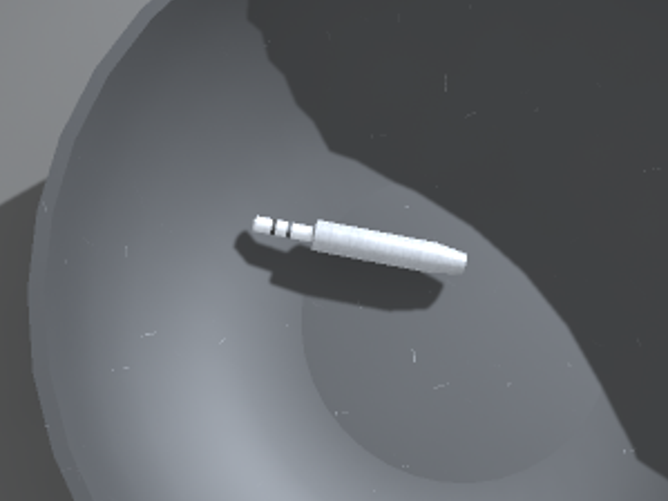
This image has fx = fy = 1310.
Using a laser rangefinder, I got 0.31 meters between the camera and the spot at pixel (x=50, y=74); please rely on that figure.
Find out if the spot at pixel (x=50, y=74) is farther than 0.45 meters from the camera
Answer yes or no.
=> no
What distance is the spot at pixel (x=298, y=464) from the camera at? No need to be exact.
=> 0.29 meters
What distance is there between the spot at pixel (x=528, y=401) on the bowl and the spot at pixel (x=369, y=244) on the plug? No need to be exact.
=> 0.05 meters
